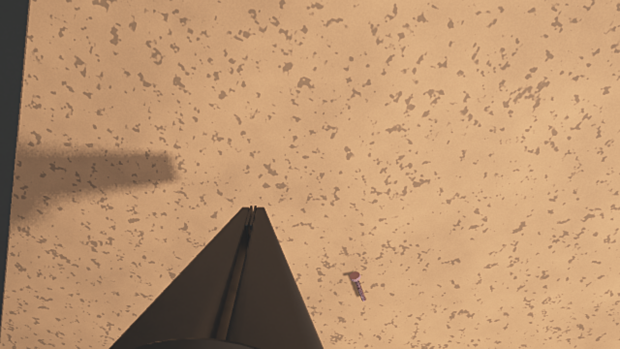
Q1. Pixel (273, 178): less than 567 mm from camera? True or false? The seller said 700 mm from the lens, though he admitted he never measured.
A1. True.

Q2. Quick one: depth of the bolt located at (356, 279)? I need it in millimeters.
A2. 248

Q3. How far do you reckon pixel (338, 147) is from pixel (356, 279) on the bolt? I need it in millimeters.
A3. 92

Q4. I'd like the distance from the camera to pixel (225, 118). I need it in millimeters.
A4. 207

